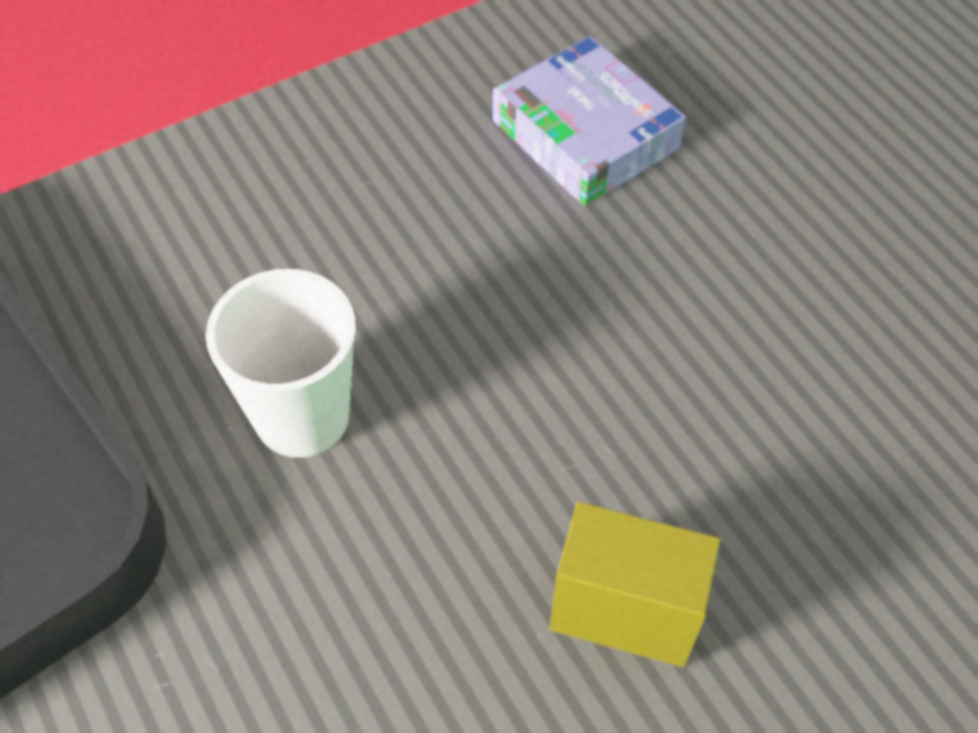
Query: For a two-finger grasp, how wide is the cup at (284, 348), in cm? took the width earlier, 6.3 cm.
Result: 6.3 cm
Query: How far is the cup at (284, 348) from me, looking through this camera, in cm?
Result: 62.7 cm
